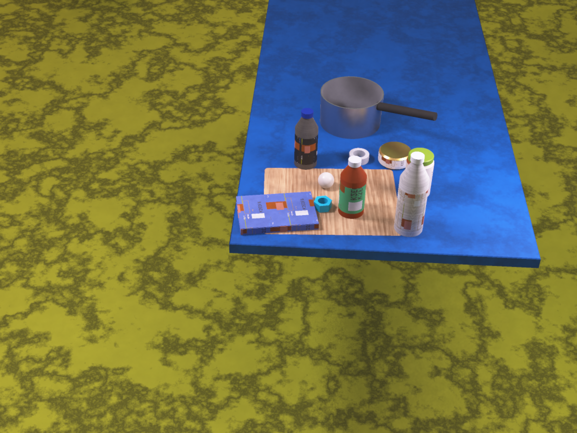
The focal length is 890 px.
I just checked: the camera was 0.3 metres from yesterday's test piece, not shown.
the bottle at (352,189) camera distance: 2.1 metres
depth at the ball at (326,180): 2.2 metres
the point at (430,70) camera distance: 2.7 metres
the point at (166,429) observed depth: 2.5 metres
